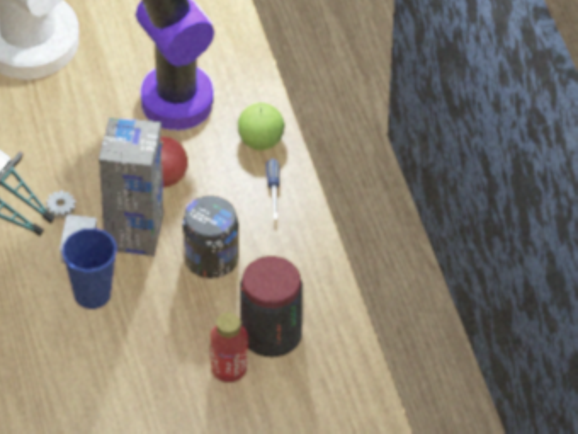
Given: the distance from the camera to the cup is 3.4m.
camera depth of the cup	3.4m
